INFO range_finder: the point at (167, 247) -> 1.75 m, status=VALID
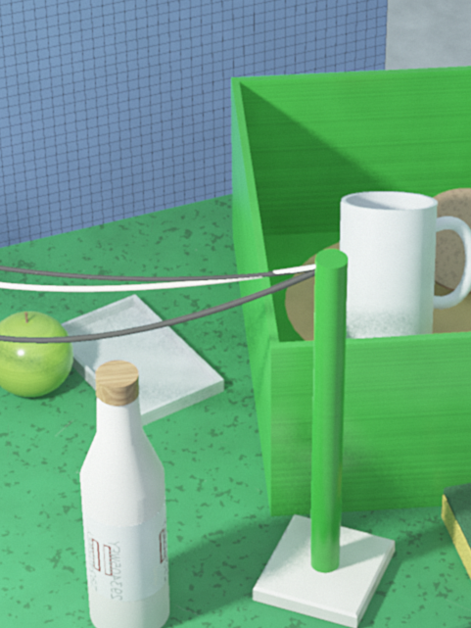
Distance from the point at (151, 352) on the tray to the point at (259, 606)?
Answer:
About 0.27 m.
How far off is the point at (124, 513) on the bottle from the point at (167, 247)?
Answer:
About 0.44 m.
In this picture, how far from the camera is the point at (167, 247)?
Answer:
1.75 m.
